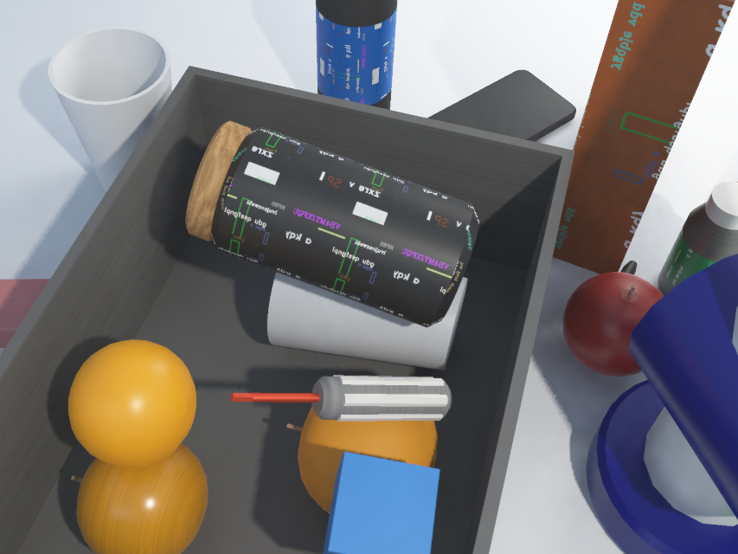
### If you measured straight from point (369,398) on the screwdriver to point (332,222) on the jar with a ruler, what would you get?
9.3 cm

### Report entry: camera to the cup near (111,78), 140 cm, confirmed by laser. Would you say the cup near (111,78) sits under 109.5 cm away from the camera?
Nope

